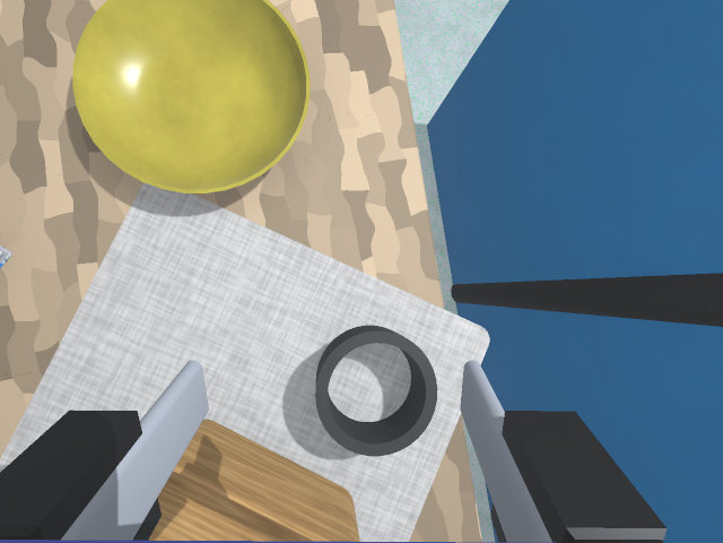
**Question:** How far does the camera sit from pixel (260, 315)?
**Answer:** 331 millimetres.

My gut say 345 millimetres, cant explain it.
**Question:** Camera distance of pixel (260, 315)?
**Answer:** 331 millimetres.

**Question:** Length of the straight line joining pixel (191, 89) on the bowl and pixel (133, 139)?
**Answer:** 65 millimetres.

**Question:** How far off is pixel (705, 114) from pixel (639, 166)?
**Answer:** 89 millimetres.

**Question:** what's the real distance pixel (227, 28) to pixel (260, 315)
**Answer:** 248 millimetres.

